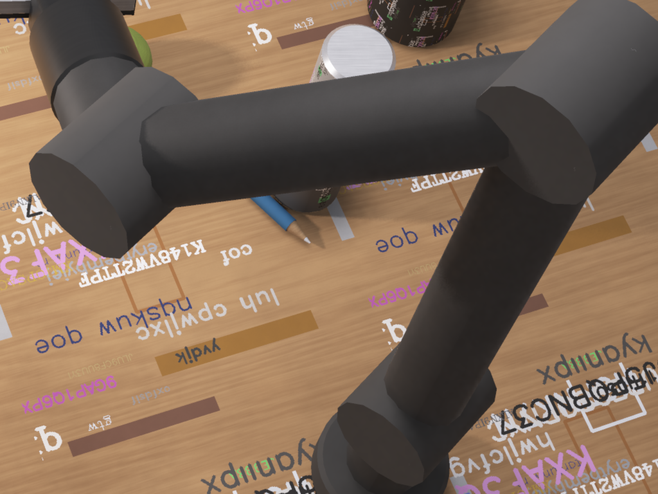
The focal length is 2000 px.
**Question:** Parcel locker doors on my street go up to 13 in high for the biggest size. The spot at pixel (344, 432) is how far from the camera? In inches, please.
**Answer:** The spot at pixel (344, 432) is at a depth of 61.8 in.

